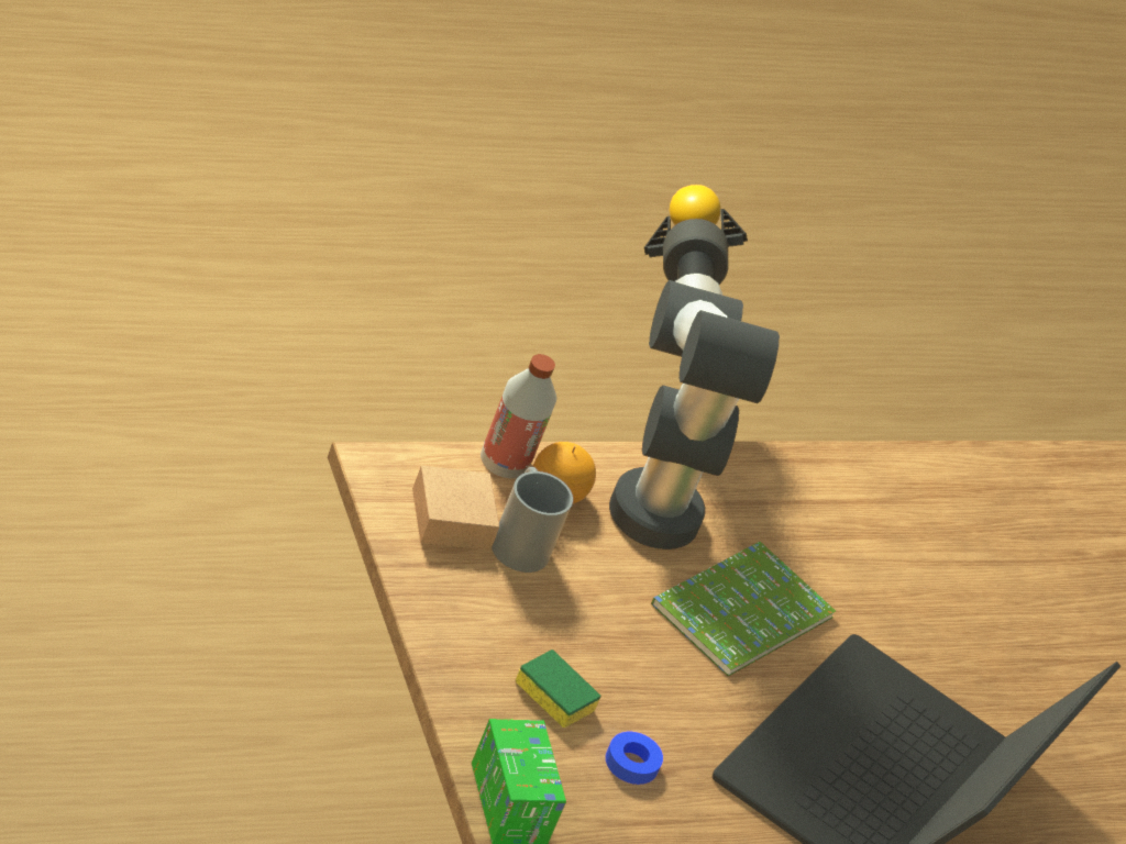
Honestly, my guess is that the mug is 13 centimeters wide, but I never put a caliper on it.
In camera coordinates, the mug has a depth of 466 centimeters.
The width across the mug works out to 7 centimeters.
